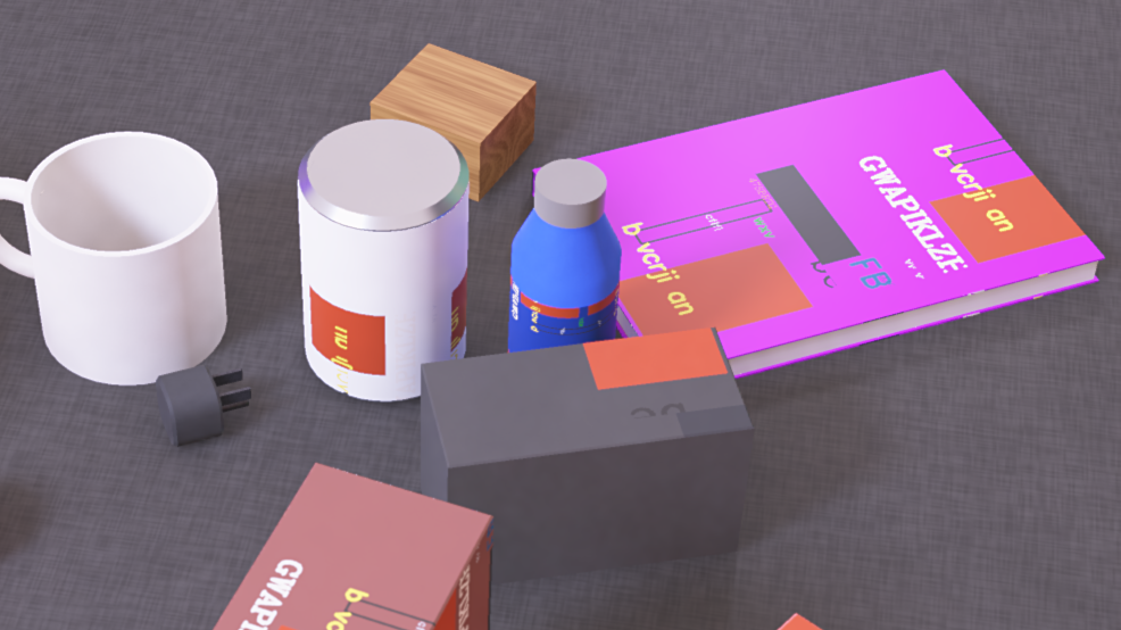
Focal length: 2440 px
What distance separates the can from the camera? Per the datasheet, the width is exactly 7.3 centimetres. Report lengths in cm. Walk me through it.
True span = 7.3 cm (your figure)
Endpoints: (301, 260), (466, 260)
Span in pixels = 466 - 301 = 165 px
Distance = focal length × true span / span in pixels = 2440 × 7.3 / 165 = 108.0 cm
